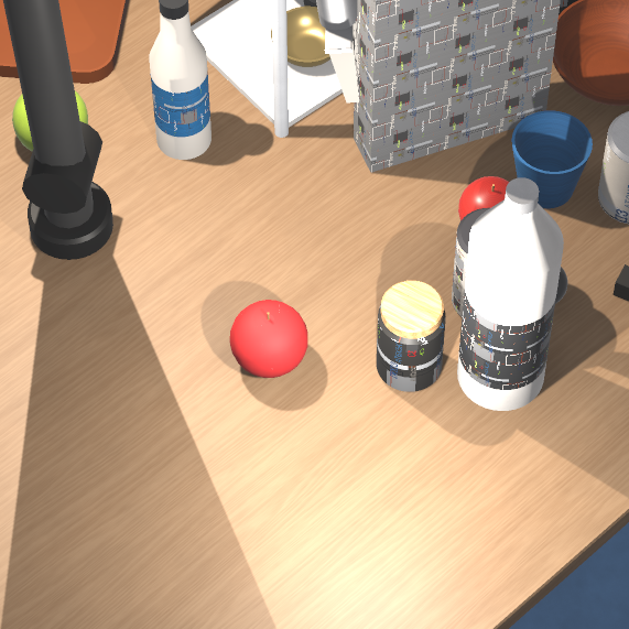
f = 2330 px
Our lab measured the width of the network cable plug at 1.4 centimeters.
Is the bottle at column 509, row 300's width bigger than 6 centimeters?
yes

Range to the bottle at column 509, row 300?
217 centimeters

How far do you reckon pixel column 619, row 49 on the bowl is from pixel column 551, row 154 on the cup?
18 centimeters

